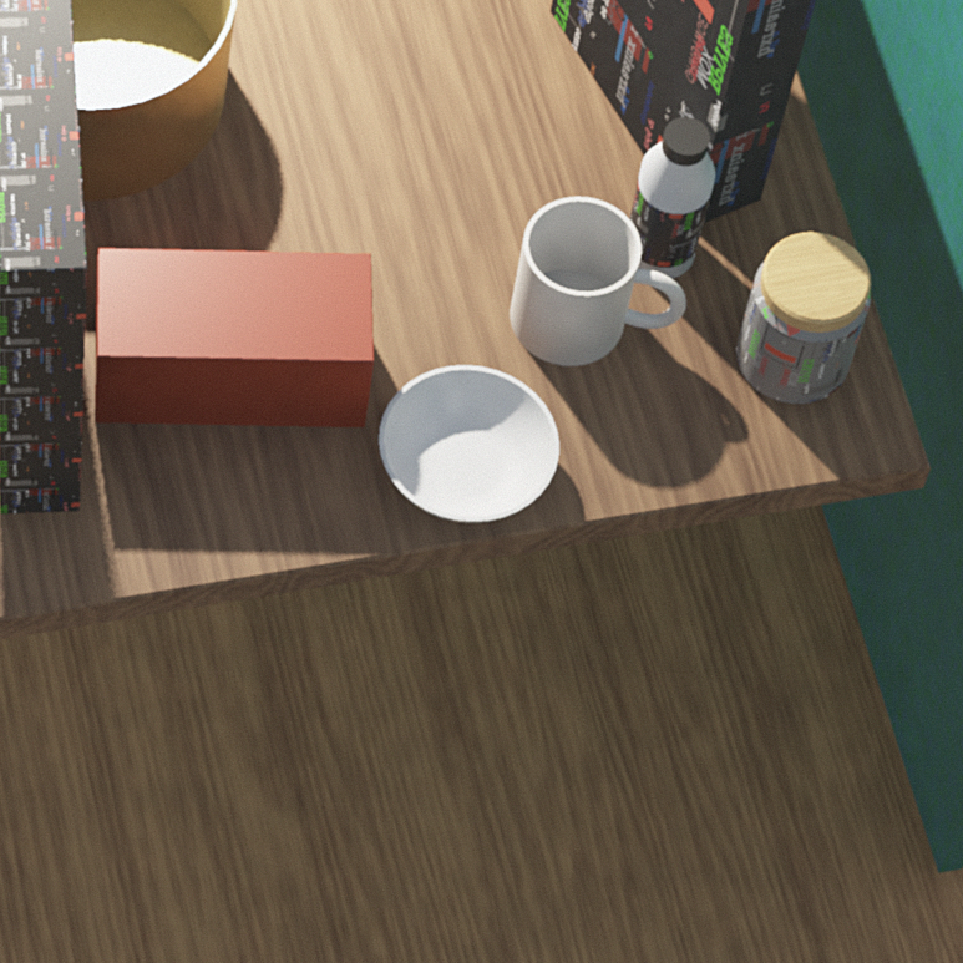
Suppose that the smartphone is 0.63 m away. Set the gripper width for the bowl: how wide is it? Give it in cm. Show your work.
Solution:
Depth ≈ 282.0 cm
Endpoints: (380, 435), (557, 452)
Size in pixels = √((557 - 380)² + (452 - 435)²) = 178 px
Focal length ≈ 4300 px
True size = depth × size in pixels / focal length = 282.0 × 178 / 4300 = 11.7 cm
